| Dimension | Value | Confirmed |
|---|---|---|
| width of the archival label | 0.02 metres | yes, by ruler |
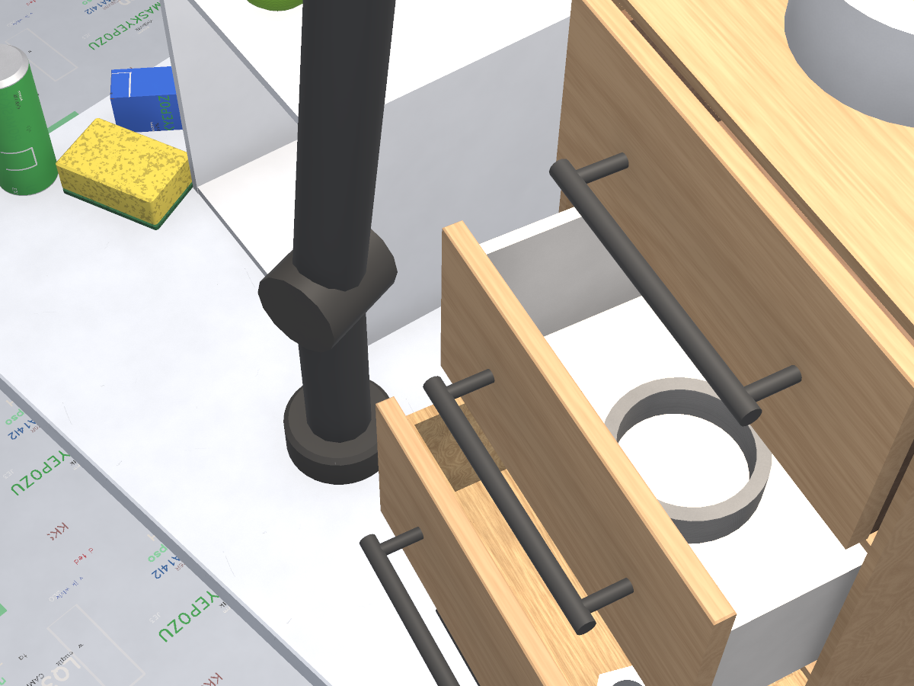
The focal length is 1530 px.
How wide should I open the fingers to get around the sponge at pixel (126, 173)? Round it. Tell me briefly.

I'd put it at 0.07 metres.

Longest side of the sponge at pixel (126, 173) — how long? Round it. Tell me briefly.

It measures roughly 0.11 metres.

